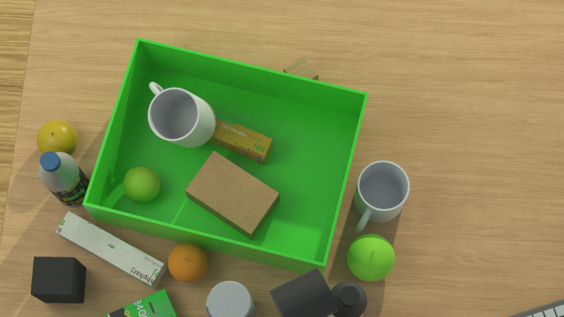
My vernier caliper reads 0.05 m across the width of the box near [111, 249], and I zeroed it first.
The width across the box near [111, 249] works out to 0.05 m.
